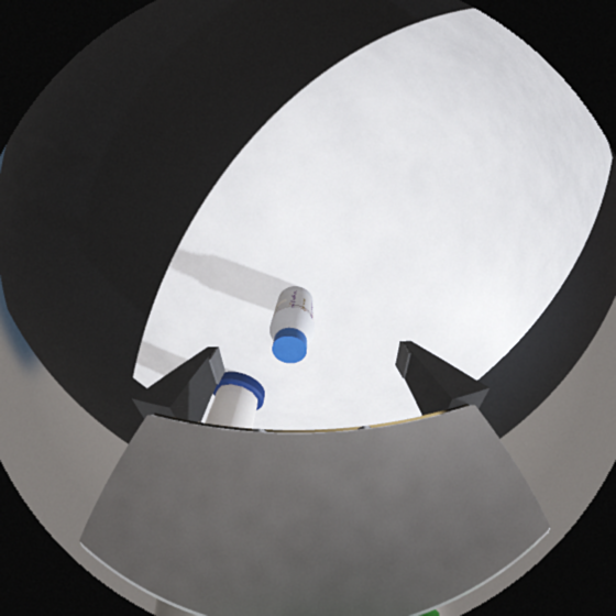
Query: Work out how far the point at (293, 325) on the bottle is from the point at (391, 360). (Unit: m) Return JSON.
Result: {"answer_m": 0.193}
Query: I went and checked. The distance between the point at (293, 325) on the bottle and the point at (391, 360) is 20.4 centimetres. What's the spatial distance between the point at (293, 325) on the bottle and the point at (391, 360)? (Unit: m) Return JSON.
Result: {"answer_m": 0.204}
